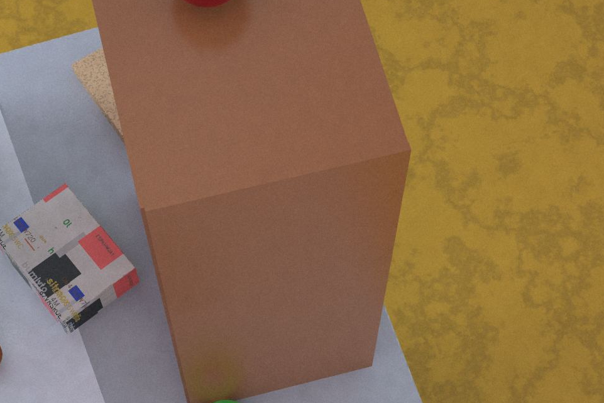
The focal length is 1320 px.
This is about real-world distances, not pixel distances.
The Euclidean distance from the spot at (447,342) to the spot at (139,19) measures 125 centimetres.
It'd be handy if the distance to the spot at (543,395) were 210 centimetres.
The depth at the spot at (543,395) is 219 centimetres.
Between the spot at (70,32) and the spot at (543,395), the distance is 109 centimetres.
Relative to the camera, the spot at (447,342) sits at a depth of 222 centimetres.
